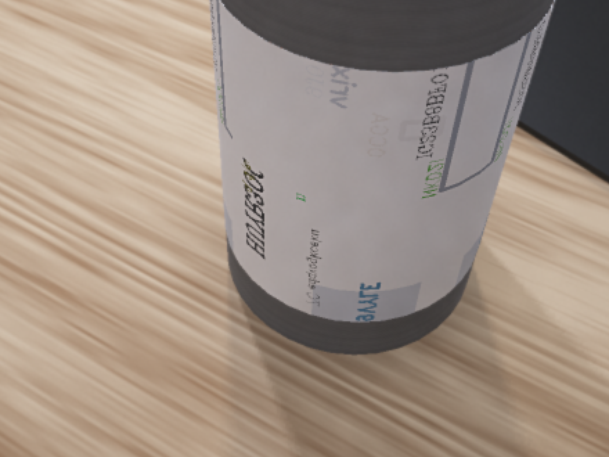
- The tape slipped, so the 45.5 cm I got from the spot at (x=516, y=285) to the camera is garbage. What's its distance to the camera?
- approximately 22 cm
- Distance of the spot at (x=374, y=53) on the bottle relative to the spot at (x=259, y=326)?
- approximately 9.6 cm
